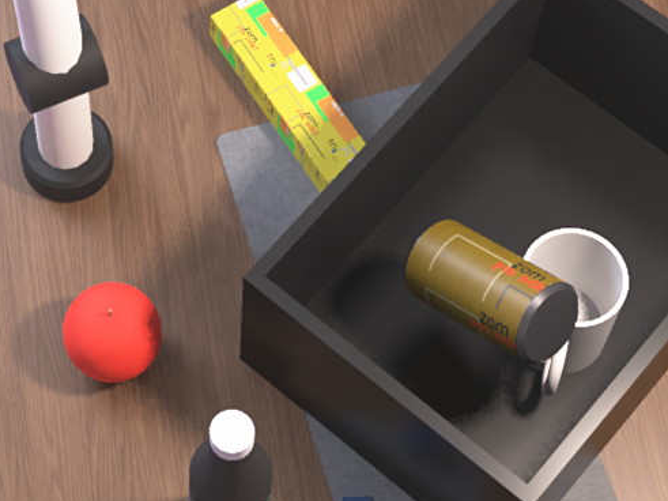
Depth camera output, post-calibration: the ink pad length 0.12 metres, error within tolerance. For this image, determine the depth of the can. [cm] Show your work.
Real size ≈ 13.4 cm
Edges: (411, 247), (570, 335)
Size in pixels = √((570 - 411)² + (335 - 247)²) = 182 px
Focal length ≈ 2230 px
Depth = focal length × real size / size in pixels = 2230 × 13.4 / 182 = 164.2 cm
